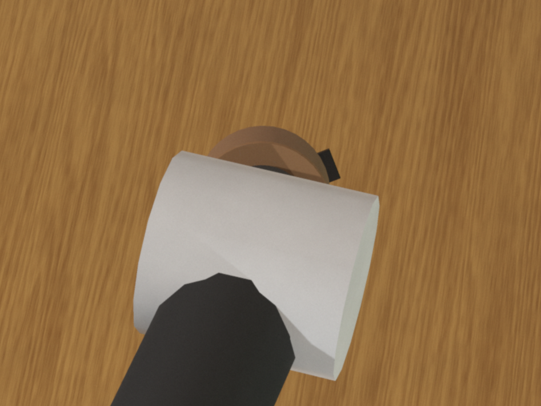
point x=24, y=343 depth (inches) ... 66
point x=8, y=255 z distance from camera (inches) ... 67
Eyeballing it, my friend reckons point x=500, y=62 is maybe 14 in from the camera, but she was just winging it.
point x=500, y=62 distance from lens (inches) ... 70
